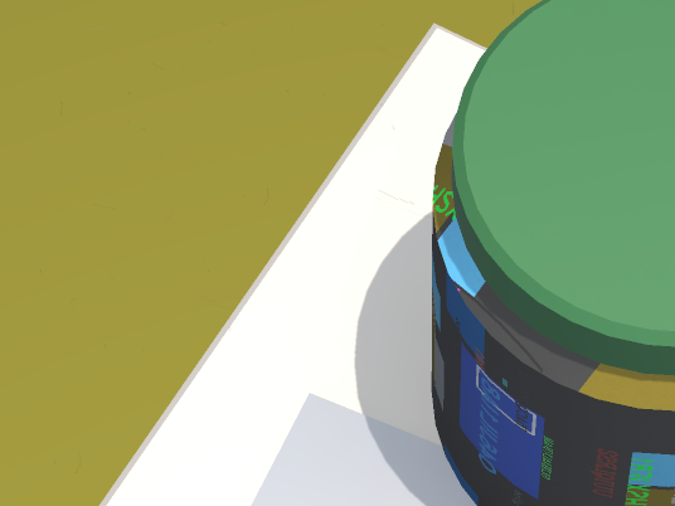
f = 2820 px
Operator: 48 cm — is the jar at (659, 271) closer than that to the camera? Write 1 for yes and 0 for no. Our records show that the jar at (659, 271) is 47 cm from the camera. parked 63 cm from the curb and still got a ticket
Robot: 1
